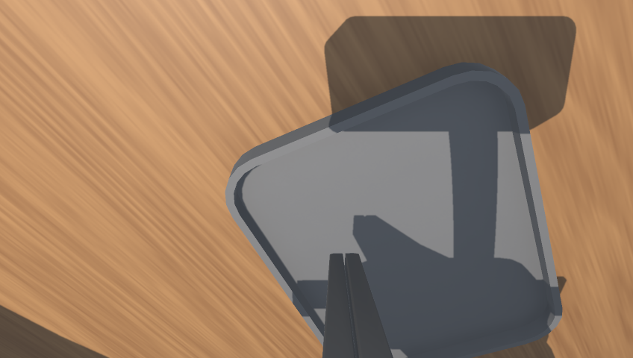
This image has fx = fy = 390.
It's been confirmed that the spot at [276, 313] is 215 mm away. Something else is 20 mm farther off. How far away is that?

235 mm.

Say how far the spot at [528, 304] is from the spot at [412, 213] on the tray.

Approx. 92 mm.

